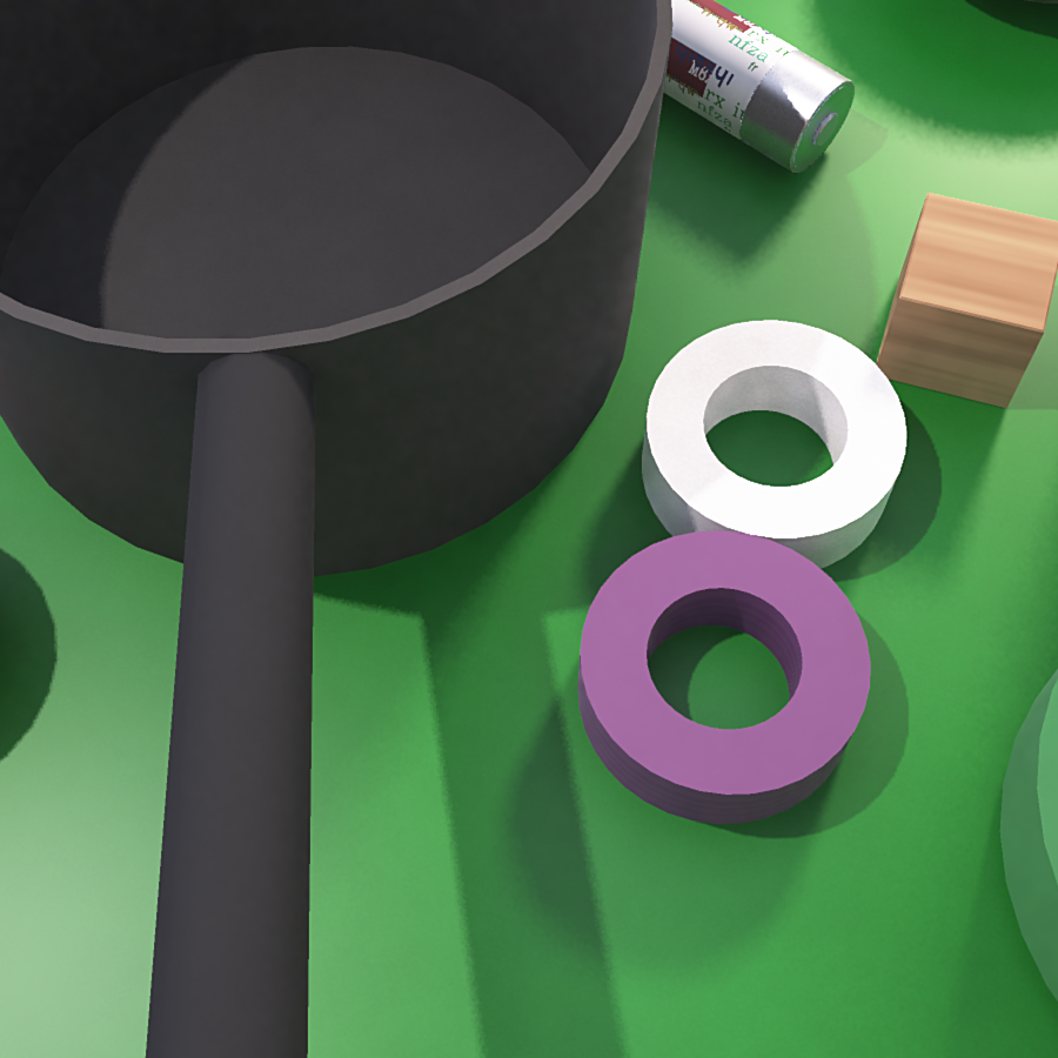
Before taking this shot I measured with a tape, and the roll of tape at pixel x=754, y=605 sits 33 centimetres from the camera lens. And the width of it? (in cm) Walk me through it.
Distance ≈ 33.0 cm (as stated)
Edge pixels: (587, 614), (850, 737)
Size in the image = sqrt((850 - 587)^2 + (737 - 614)^2) = 290 px
Focal length ≈ 1590 px
True size = distance * size in the image / focal length = 33.0 * 290 / 1590 = 6.0 cm
